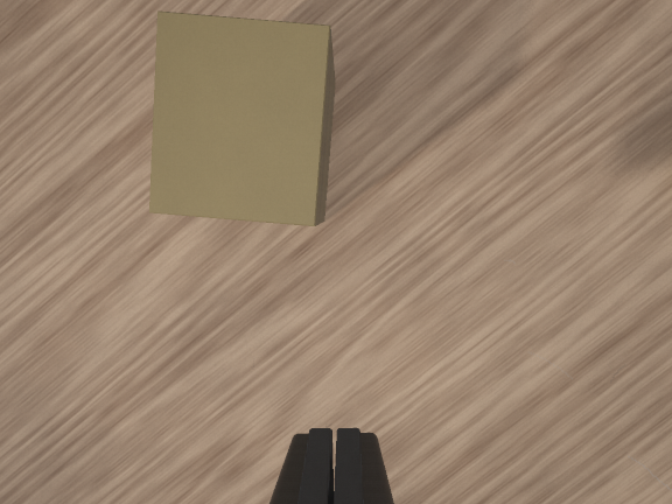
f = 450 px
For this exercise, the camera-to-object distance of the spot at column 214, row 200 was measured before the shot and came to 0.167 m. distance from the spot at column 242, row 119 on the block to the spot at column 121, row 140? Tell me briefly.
Straight line: 0.111 m.

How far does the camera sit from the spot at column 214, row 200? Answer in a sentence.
That's 0.167 m.

